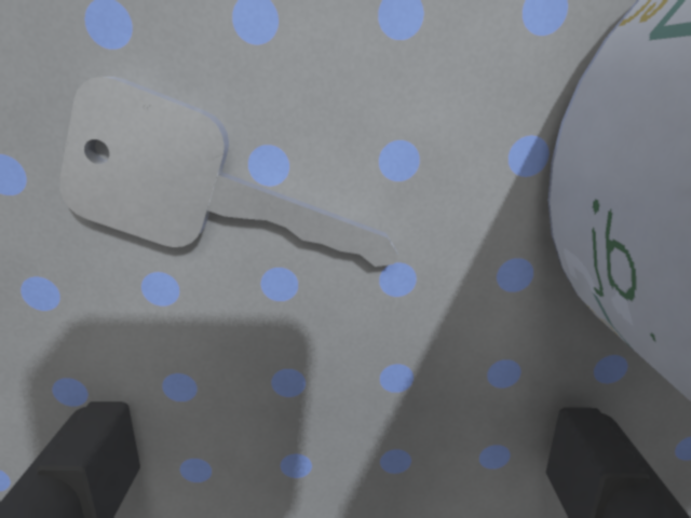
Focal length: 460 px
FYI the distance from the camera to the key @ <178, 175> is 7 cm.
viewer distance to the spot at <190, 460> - 9 cm
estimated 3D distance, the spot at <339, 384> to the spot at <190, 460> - 4 cm
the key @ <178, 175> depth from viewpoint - 7 cm
